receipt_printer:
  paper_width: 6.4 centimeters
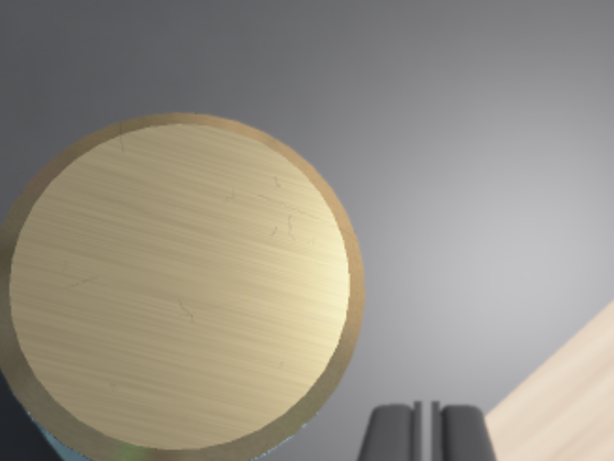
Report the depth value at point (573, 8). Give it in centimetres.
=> 34.8 centimeters
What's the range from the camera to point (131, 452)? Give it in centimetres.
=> 15.6 centimeters
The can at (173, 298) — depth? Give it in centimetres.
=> 16.3 centimeters
